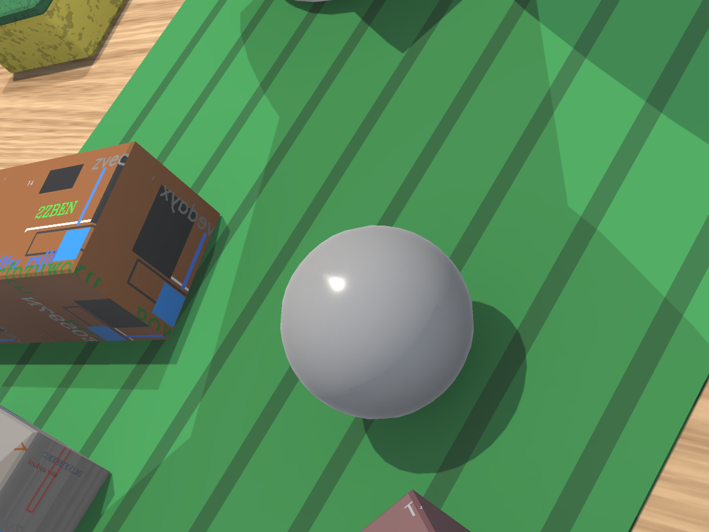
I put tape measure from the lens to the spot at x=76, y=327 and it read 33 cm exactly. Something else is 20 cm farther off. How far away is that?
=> 53 cm
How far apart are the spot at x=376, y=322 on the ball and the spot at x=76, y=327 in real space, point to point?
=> 14.7 cm
